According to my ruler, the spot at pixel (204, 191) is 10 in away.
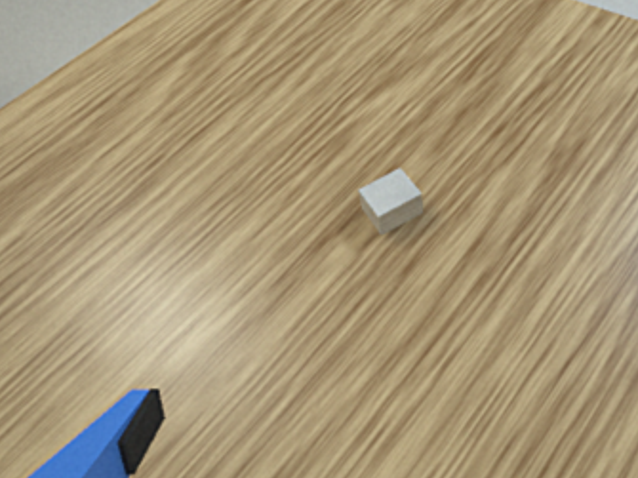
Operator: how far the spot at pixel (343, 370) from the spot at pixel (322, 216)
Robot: I get 2.9 in.
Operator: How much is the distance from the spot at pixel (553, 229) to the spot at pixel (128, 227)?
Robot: I get 7.5 in.
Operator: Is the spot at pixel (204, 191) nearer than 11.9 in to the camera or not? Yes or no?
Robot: yes
